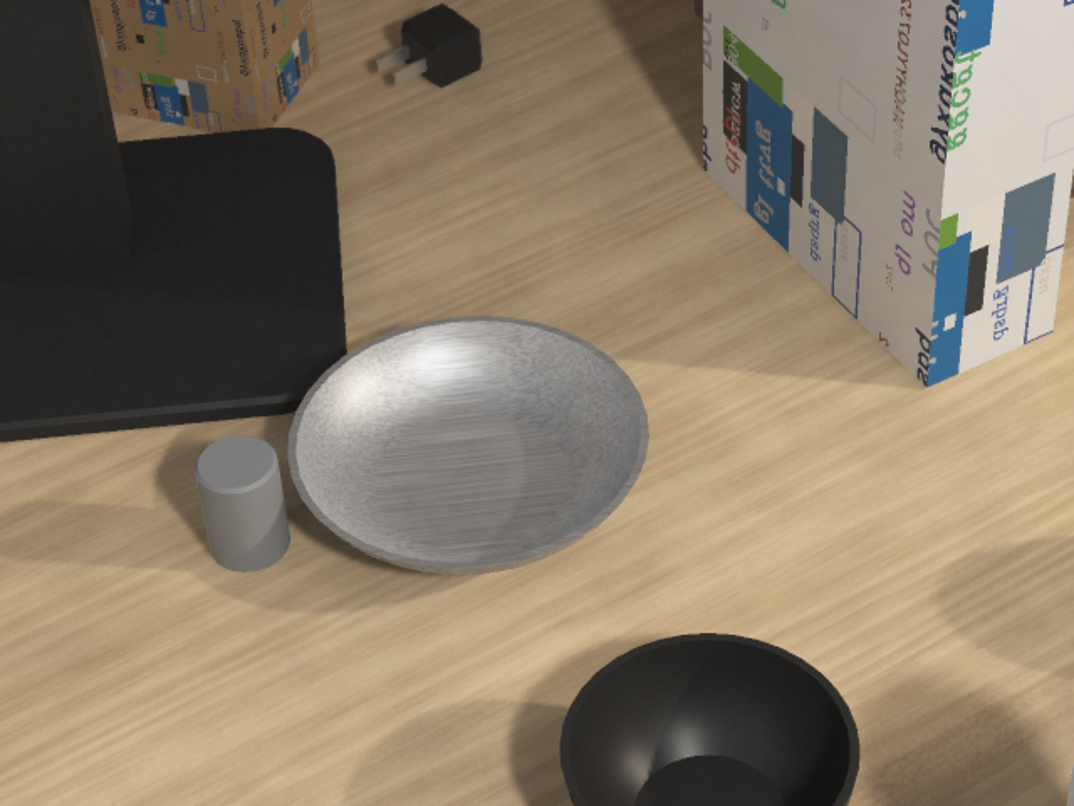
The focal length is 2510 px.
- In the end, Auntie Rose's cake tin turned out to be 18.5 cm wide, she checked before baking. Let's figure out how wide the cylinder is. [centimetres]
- Around 2.8 cm
